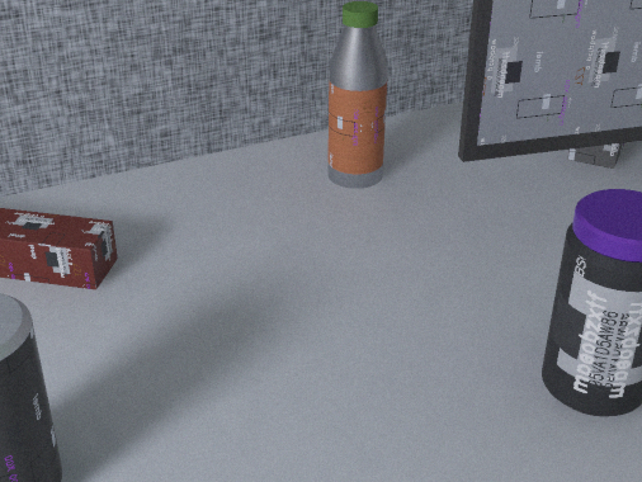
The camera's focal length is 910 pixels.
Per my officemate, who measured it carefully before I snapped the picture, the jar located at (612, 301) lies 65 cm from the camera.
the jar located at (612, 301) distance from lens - 65 cm
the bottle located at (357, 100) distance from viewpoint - 95 cm
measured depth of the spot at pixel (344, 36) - 93 cm
